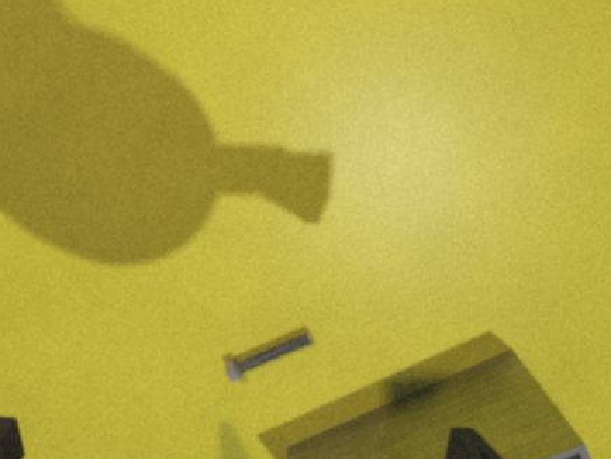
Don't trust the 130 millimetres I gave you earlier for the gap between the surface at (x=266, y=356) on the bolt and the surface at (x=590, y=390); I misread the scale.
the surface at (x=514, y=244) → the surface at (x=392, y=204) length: 60 millimetres.
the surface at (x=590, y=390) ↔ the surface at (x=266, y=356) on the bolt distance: 170 millimetres.
